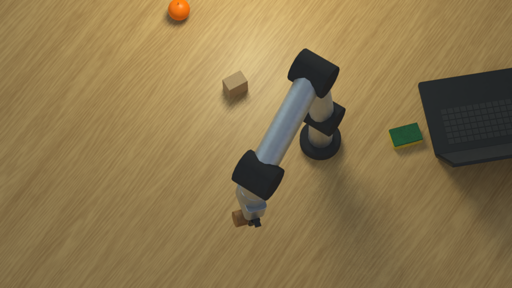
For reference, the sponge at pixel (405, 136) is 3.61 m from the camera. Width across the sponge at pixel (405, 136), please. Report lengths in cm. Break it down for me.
Distance ≈ 361.0 cm (your figure)
Edges: (403, 126), (408, 146)
Size in pixels = √((408 - 403)² + (146 - 126)²) = 21 px
Focal length ≈ 1270 px
Actual size = distance × size in pixels / focal length = 361.0 × 21 / 1270 = 6.0 cm
